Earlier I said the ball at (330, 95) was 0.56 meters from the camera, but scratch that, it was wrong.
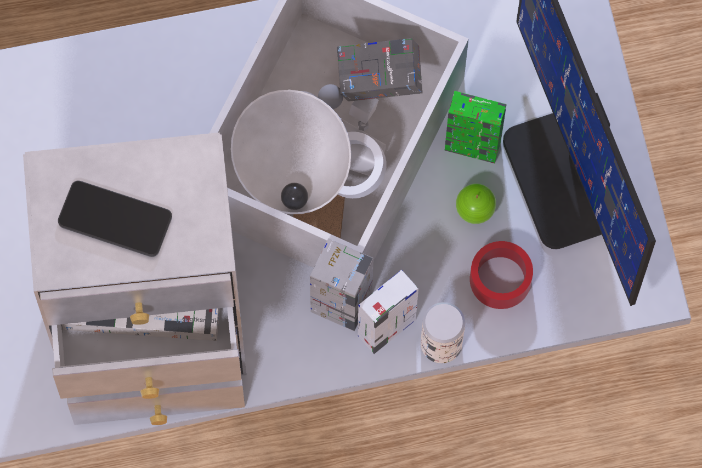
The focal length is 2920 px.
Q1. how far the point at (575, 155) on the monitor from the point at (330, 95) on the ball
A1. 0.4 meters

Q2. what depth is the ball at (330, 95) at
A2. 4.6 meters

